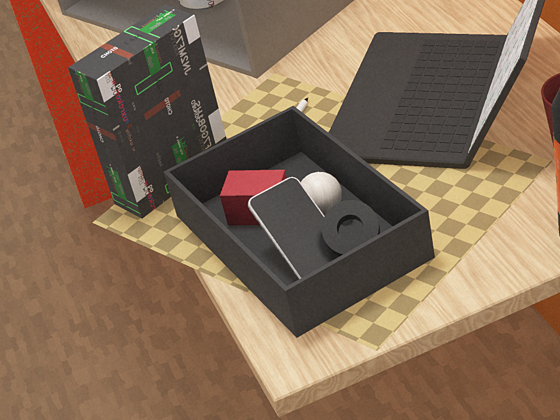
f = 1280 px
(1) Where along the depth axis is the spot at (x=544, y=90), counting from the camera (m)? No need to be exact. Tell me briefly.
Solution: 1.6 meters or so.
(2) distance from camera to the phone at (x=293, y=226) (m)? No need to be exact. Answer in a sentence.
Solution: It's 1.5 meters away.
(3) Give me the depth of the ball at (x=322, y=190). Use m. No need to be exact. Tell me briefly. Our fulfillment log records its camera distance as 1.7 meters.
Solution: 1.7 meters.
